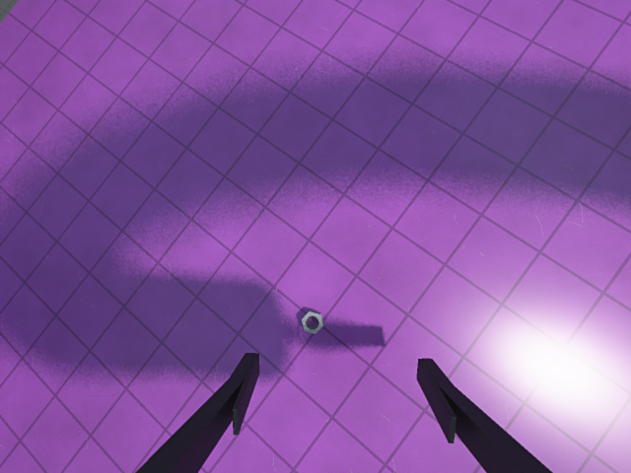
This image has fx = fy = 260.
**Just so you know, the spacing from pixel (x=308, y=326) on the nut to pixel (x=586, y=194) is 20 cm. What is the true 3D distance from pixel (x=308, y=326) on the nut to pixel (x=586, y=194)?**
20 cm

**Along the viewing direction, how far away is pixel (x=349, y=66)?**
20 cm

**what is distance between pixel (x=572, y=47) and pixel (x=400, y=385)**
26 cm

